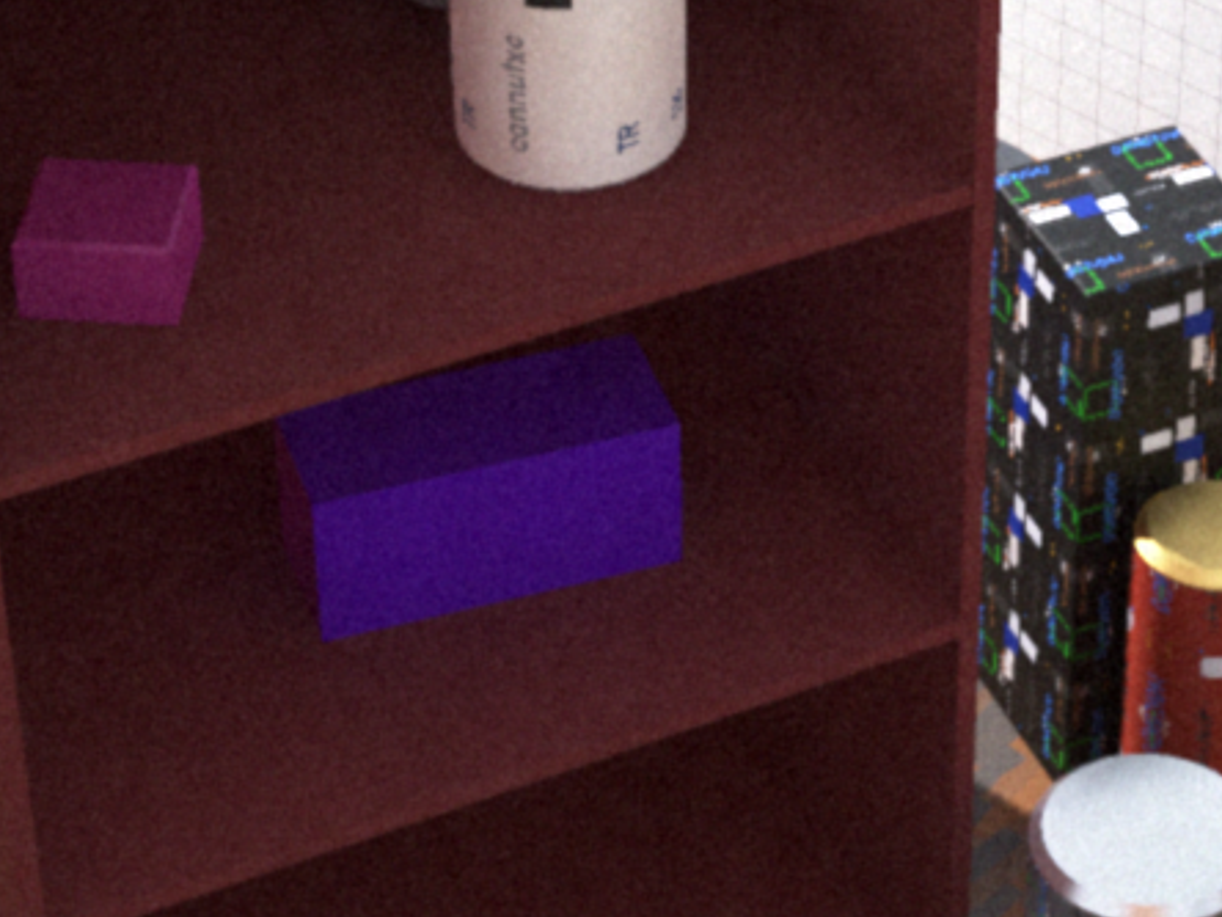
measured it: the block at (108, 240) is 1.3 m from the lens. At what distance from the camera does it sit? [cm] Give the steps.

Distance ≈ 130.0 cm (given)
There's nothing to calculate: the depth is 130.0 cm.
